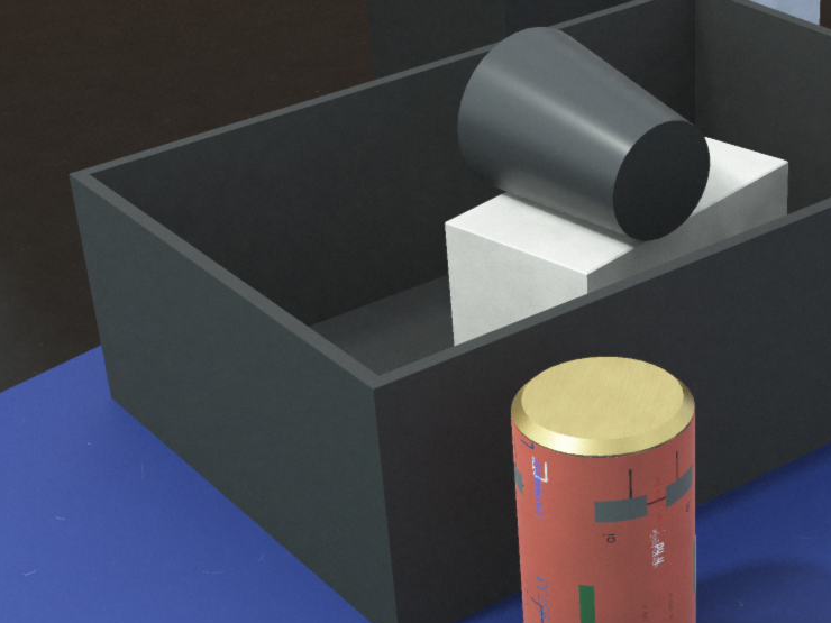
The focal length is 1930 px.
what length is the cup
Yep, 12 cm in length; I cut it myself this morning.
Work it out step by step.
True span = 12.0 cm (as stated)
So the length is 12.0 cm.
